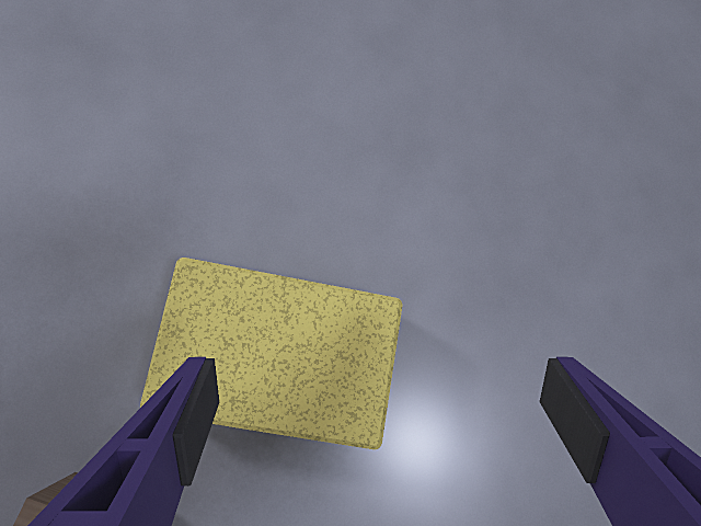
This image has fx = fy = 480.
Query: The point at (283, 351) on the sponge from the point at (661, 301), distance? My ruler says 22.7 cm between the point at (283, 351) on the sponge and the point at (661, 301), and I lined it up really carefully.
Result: 22.7 cm.
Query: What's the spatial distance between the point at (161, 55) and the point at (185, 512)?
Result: 24.5 cm.
